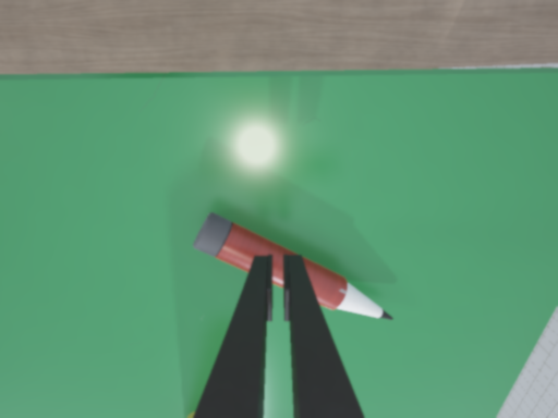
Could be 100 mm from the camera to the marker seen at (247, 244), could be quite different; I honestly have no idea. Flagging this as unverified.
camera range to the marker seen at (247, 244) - 122 mm
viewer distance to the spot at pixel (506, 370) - 190 mm
